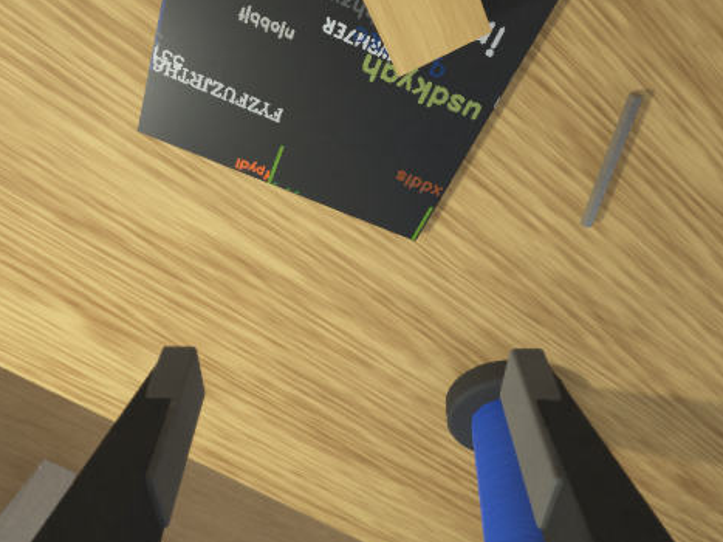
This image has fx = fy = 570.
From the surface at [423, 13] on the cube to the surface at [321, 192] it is 4.9 inches.
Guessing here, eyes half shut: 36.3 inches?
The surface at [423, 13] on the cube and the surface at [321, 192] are 4.9 inches apart.
